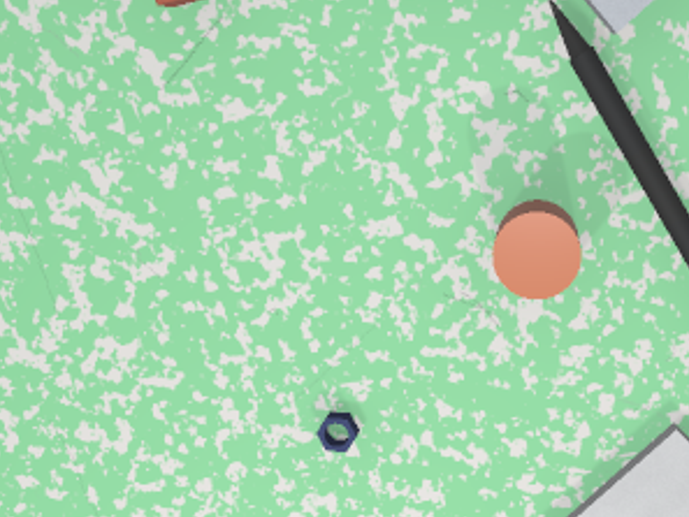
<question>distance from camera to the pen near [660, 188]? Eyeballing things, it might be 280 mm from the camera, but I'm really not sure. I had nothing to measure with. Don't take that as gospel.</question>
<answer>About 320 mm</answer>
